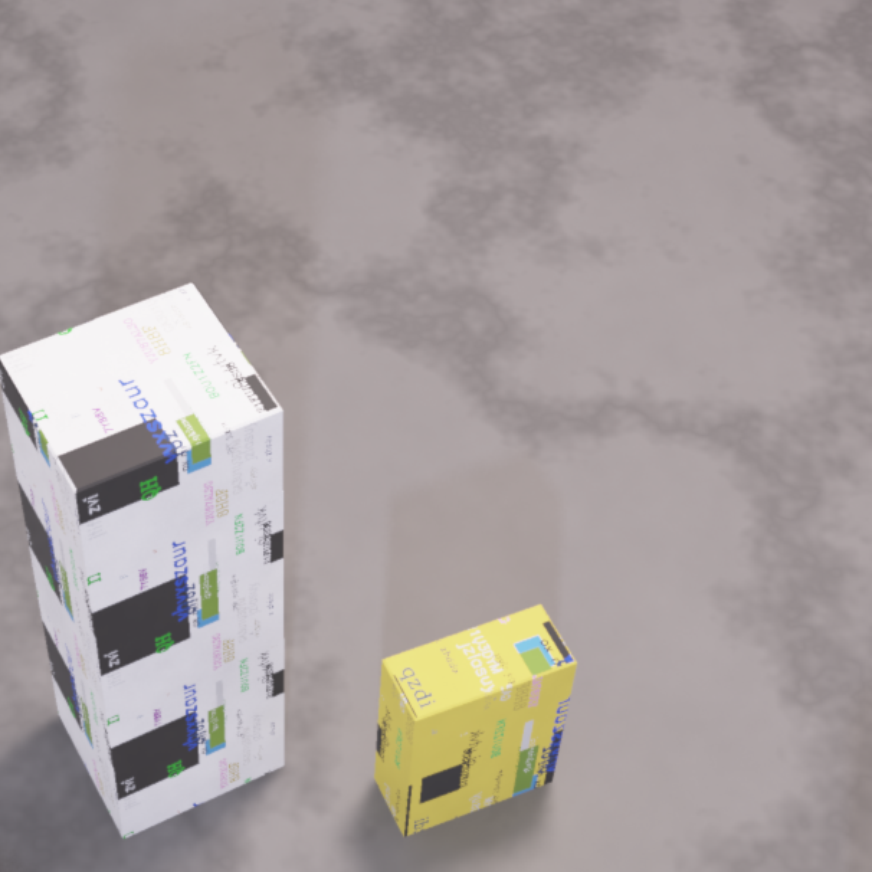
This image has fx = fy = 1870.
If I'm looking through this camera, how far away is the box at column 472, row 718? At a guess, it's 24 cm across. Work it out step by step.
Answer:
Actual size ≈ 8.4 cm
Opposite edges: (376, 754), (572, 682)
Size in pixels = √((572 - 376)² + (754 - 682)²) = 209 px
Distance = focal length · actual size / size in pixels = 1870 · 8.4 / 209 = 75.2 cm
